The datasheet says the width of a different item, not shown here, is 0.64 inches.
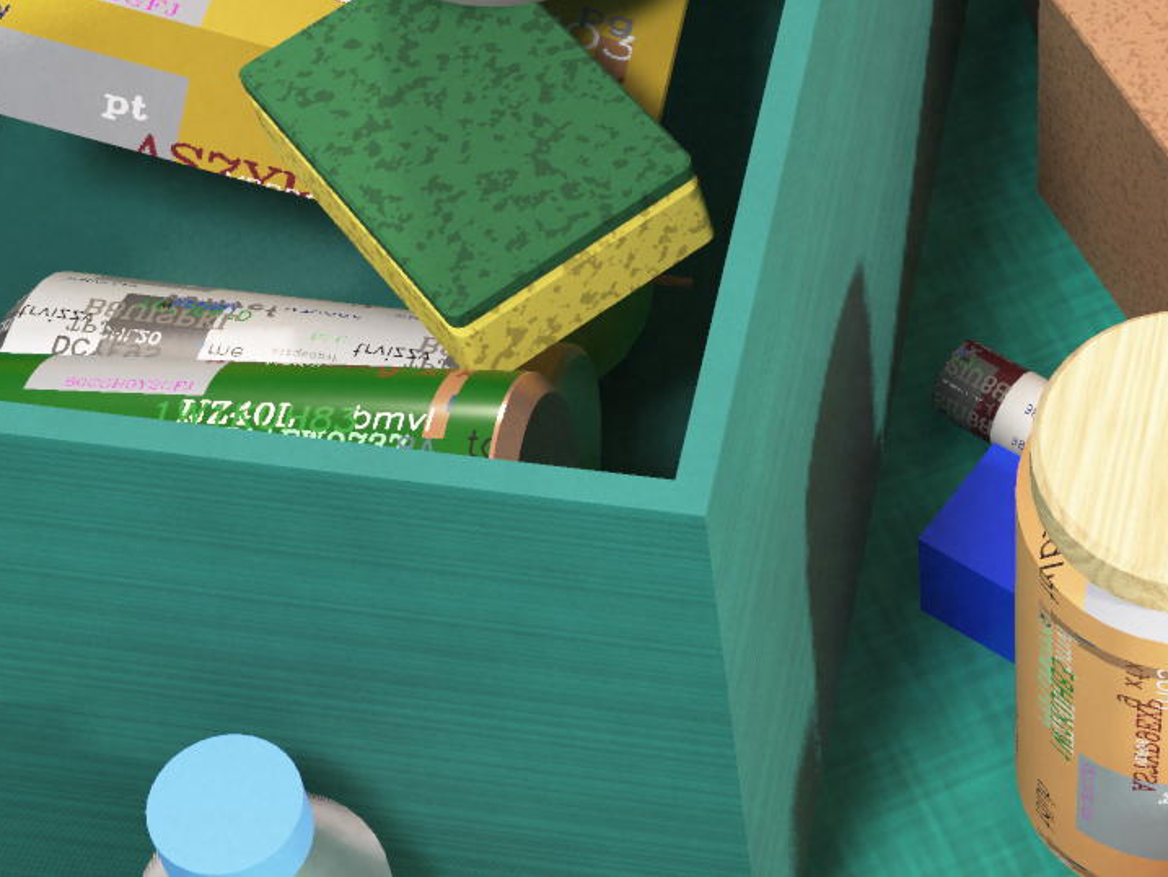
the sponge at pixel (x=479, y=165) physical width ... 2.6 inches
